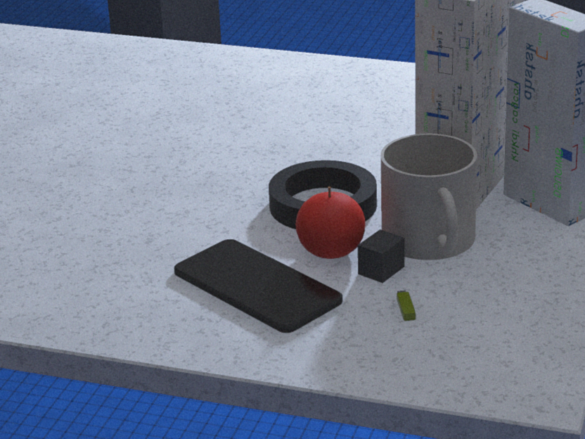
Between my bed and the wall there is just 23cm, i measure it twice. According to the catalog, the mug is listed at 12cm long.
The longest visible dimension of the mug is 12cm.
